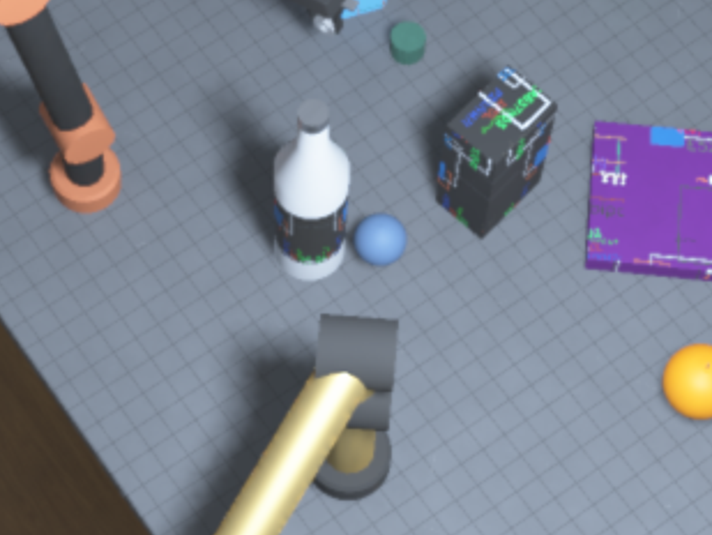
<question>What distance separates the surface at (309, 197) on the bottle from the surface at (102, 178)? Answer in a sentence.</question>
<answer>In the real scene, the surface at (309, 197) on the bottle and the surface at (102, 178) are separated by 0.9 feet, point to point.</answer>
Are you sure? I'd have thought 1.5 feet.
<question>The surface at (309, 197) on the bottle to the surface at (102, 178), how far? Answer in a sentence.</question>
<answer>In the real scene, the surface at (309, 197) on the bottle and the surface at (102, 178) are separated by 0.9 feet, point to point.</answer>
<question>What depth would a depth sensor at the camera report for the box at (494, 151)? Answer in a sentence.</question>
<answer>Relative to the camera, the box at (494, 151) sits at a depth of 7.4 feet.</answer>
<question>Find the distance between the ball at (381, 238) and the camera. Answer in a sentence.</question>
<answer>The distance between the lens and the ball at (381, 238) is 7.7 feet.</answer>
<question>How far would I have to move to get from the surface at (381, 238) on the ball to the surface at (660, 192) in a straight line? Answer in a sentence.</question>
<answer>The Euclidean distance from the surface at (381, 238) on the ball to the surface at (660, 192) measures 1 foot.</answer>
